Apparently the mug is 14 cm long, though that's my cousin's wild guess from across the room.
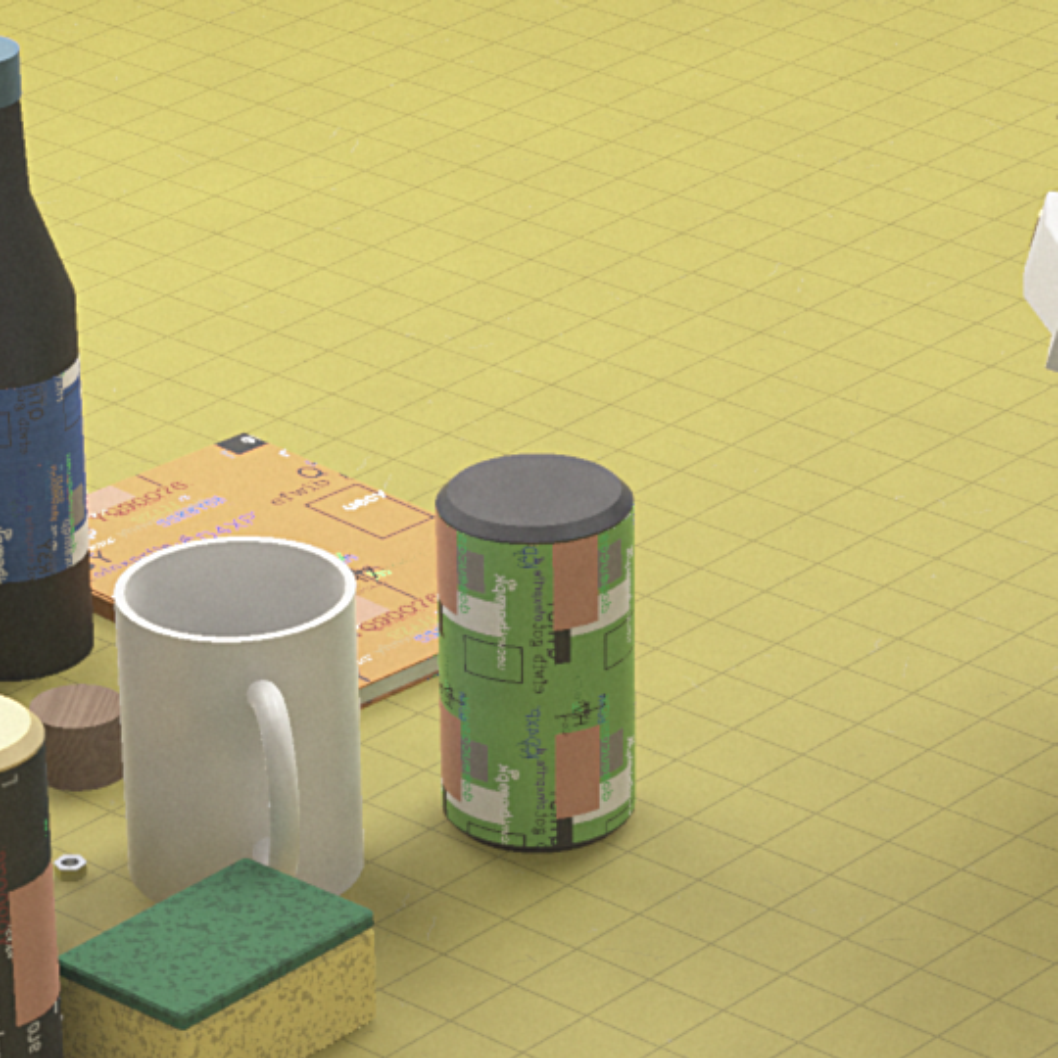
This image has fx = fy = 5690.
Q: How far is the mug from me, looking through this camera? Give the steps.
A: True size ~ 11.2 cm
Opposite edges: (232, 537), (246, 856)
Size in pixels = sqrt((246 - 232)**2 + (856 - 537)**2) = 319 px
Depth = focal length * true size / size in pixels = 5690 * 11.2 / 319 = 199.8 cm
